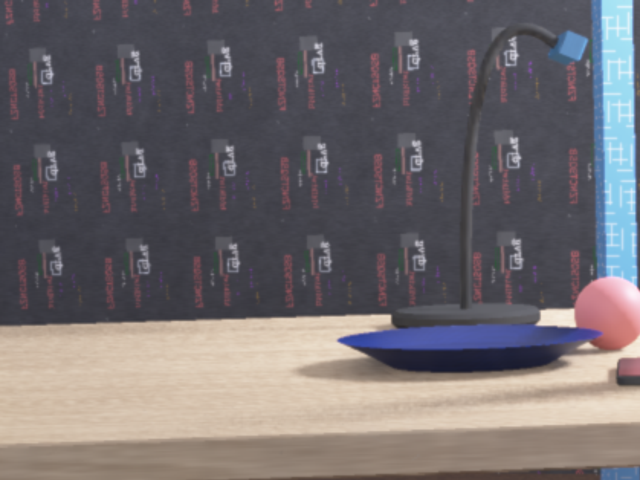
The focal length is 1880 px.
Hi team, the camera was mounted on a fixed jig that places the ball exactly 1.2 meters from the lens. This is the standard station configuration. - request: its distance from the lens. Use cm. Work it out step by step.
Distance from the camera = 120.0 cm, as given
No estimate is needed, so the answer is 120.0 cm.
